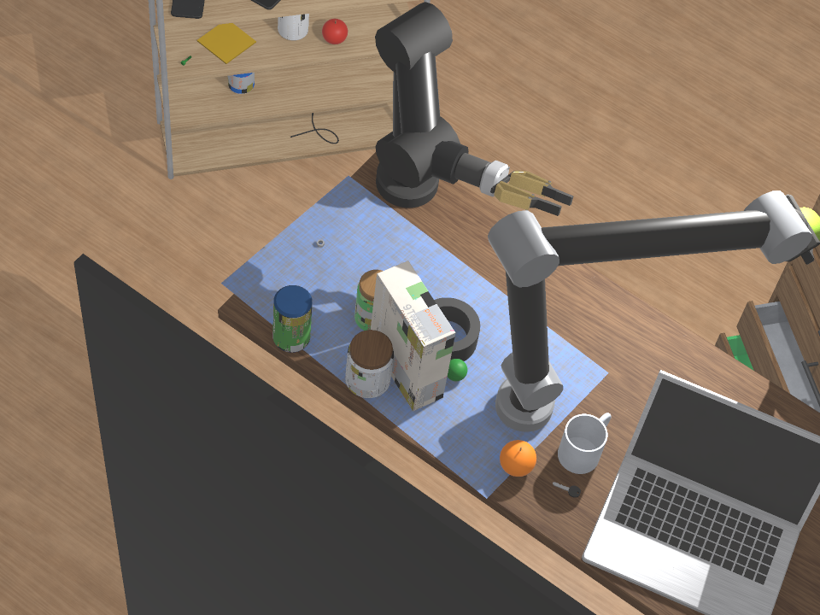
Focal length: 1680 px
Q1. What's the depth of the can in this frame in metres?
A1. roughly 2.86 m

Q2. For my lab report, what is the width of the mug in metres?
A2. roughly 0.07 m

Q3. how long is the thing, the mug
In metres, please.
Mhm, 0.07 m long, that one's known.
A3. 0.07 m

